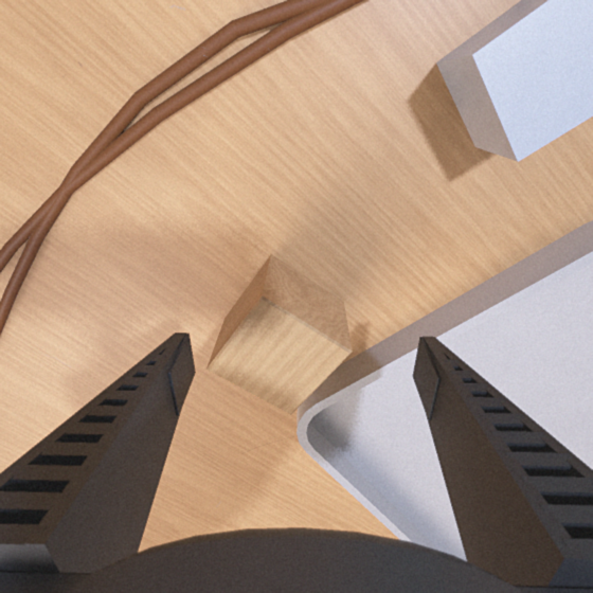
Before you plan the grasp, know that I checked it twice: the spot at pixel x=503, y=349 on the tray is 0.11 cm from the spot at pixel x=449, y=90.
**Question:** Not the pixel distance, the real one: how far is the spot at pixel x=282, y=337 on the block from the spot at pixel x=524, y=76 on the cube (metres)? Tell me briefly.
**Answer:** Just about 0.101 m.

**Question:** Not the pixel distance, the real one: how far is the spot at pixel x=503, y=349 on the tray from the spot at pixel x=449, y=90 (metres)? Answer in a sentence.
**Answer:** That 0.11 cm doesn't fit this picture. I'd estimate 0.112 m.

